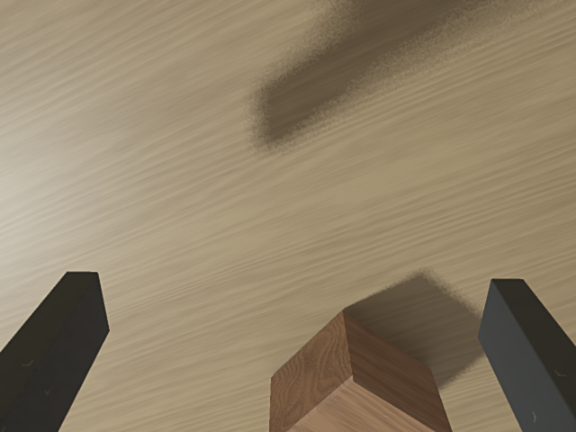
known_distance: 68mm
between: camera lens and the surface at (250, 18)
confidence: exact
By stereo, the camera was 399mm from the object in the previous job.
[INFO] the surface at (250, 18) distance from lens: 68mm
